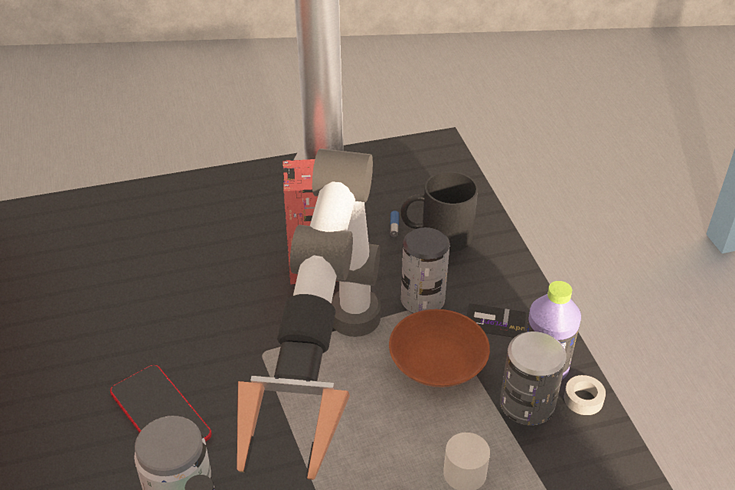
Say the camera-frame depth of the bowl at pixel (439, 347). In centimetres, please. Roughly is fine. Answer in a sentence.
The camera sees the bowl at pixel (439, 347) at a depth of 133 cm.

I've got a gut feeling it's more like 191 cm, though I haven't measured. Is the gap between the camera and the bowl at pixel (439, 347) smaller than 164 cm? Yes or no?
Yes

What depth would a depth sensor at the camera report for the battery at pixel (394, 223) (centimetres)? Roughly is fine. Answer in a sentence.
The camera depth at the battery at pixel (394, 223) is 151 cm.

